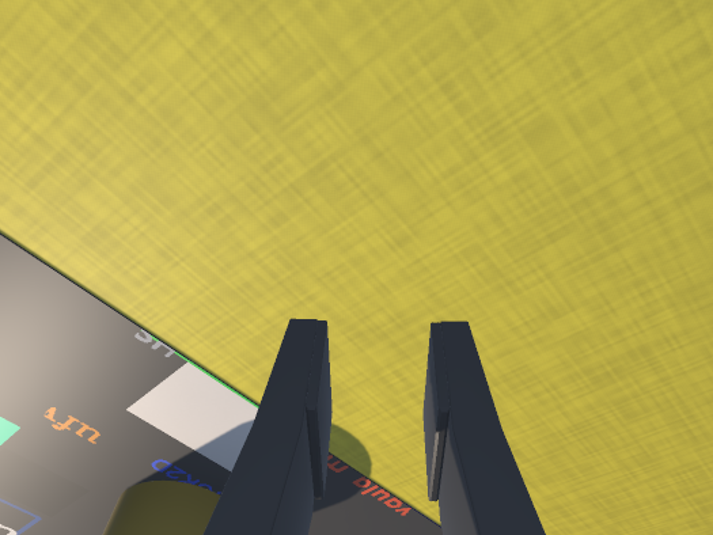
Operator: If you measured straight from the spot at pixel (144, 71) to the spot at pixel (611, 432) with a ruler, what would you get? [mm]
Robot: About 166 mm
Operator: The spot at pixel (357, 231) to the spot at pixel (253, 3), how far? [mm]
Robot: About 56 mm
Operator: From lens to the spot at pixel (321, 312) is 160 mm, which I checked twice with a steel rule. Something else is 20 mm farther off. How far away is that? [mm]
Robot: 180 mm
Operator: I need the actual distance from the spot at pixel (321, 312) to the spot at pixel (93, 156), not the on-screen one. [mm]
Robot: About 68 mm
